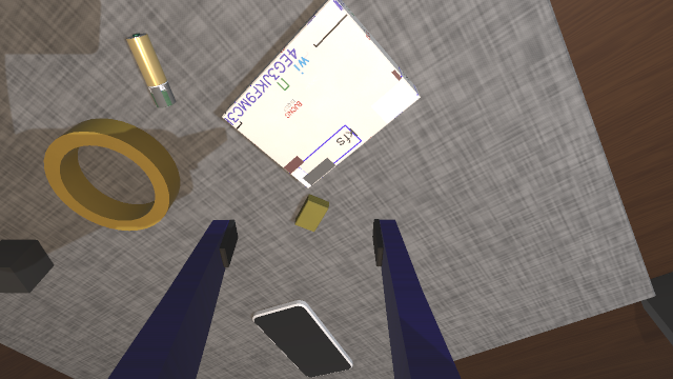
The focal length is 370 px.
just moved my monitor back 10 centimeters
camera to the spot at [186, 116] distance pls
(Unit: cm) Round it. The camera is 29 centimeters from the spot at [186, 116].
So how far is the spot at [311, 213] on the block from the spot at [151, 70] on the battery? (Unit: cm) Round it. Close to 17 centimeters.
